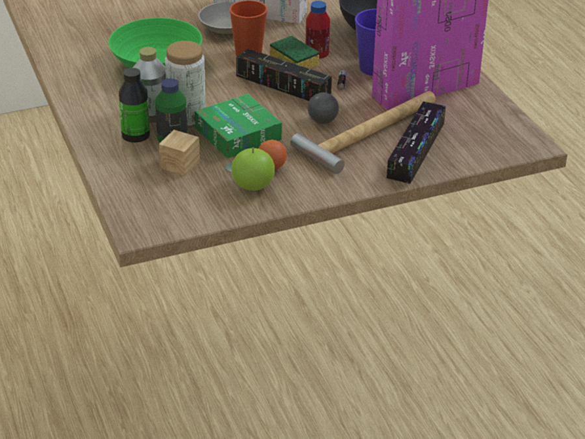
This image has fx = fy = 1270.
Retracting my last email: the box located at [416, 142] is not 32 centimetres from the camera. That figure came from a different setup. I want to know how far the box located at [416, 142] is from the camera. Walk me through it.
Physical span ≈ 5.2 cm
Endpoints: (403, 135), (429, 149)
Span in pixels = √((429 - 403)² + (149 - 135)²) = 30 px
Distance from the camera = focal length × physical span / span in pixels = 1270 × 5.2 / 30 = 220.1 cm
